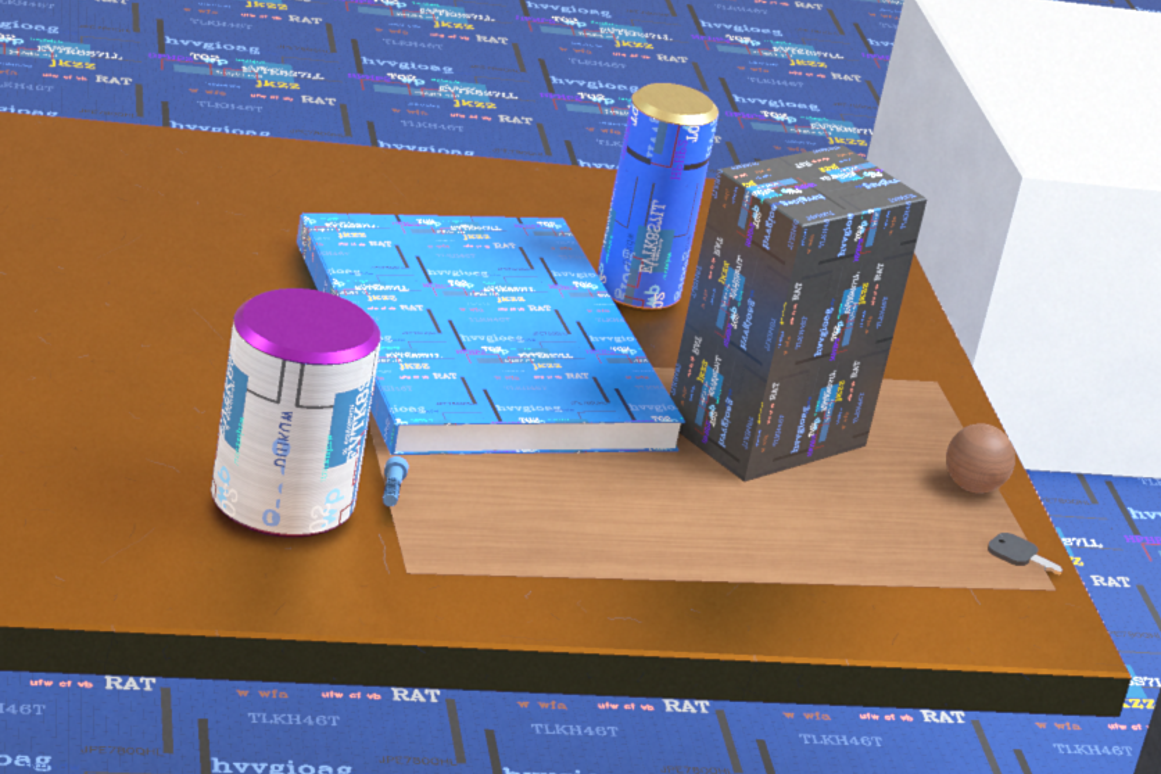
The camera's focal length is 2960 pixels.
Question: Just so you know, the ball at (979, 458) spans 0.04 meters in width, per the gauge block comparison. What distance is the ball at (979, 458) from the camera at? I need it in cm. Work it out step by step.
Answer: Actual span = 4.0 cm, as given
Edges: (956, 434), (1004, 482)
Span in the image = √((1004 − 956)² + (482 − 434)²) = 68 px
Distance = focal length × actual span ÷ span in the image = 2960 × 4.0 ÷ 68 = 174.1 cm
